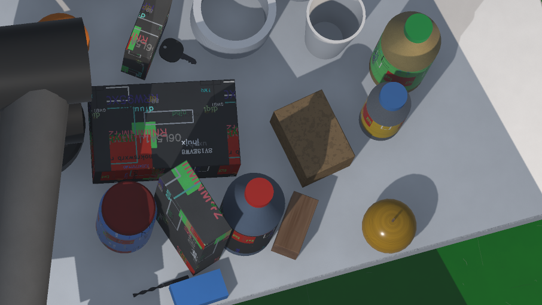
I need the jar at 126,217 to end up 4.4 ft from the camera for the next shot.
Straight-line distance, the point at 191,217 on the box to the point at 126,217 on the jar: 0.3 ft.
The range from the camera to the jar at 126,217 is 11.1 ft.
